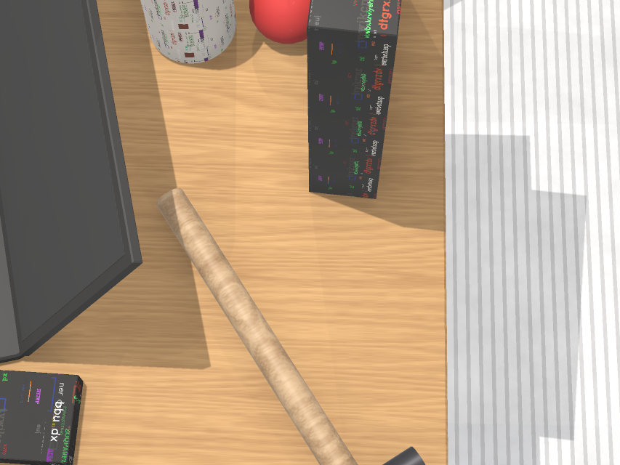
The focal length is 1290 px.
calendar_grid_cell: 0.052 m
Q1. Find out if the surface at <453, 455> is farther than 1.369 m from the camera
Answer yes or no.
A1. Yes

